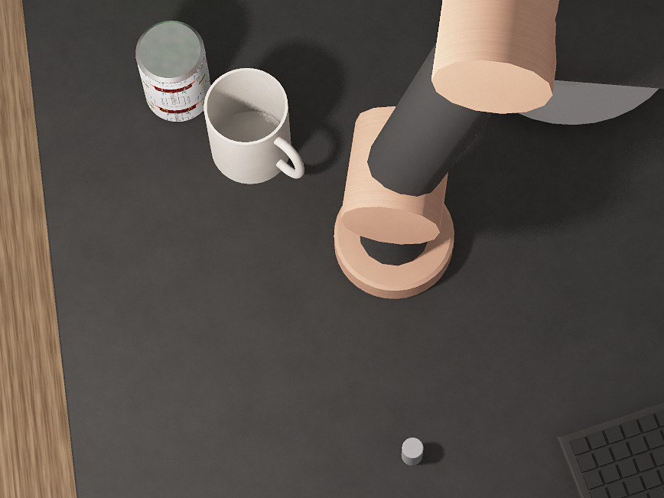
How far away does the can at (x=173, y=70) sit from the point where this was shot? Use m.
2.02 m
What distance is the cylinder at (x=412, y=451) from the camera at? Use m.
1.95 m
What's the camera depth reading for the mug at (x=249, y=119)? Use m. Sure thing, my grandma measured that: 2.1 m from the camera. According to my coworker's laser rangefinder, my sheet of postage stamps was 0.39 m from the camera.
2.1 m
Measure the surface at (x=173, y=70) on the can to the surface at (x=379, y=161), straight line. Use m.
0.32 m
